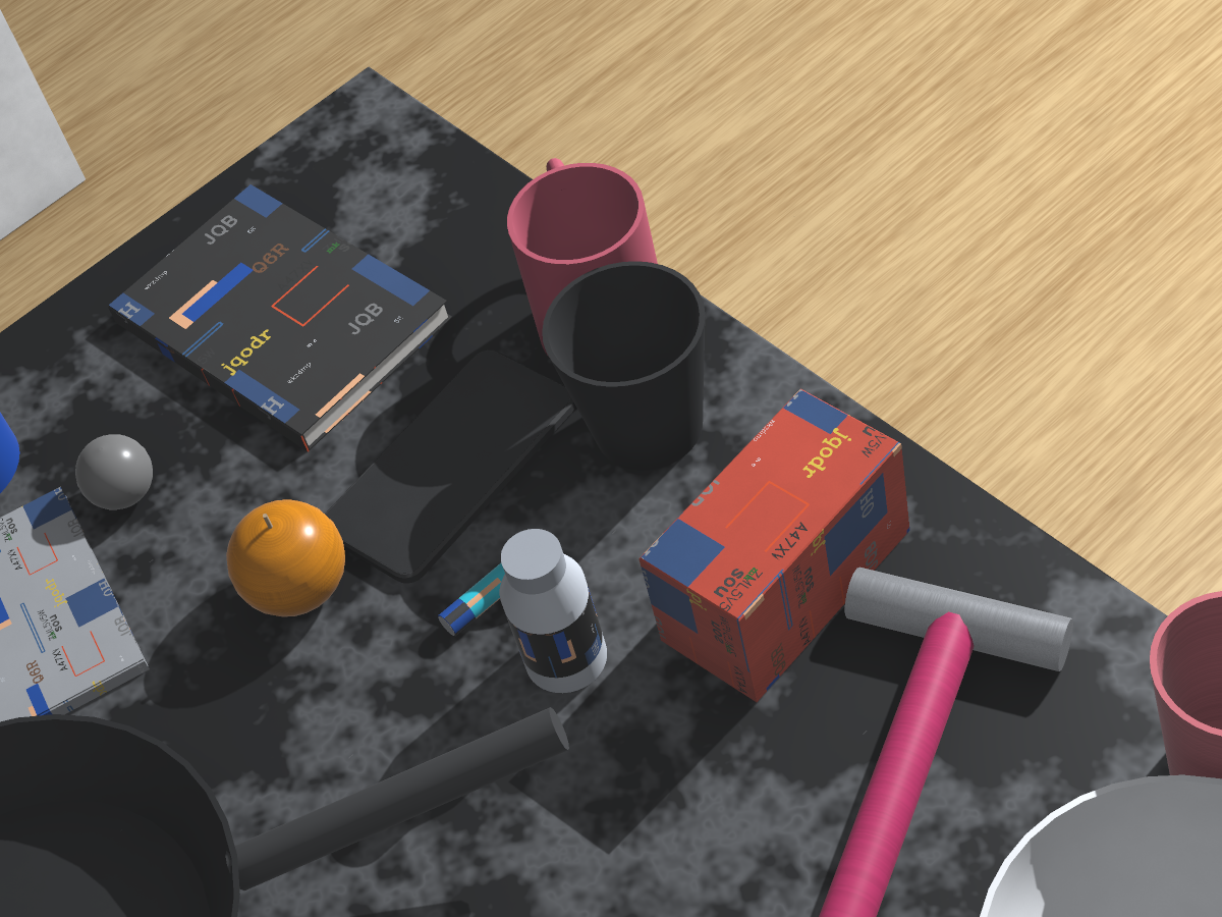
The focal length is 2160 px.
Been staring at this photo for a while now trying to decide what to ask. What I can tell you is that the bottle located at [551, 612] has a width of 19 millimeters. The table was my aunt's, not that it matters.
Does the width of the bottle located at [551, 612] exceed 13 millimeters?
Yep.
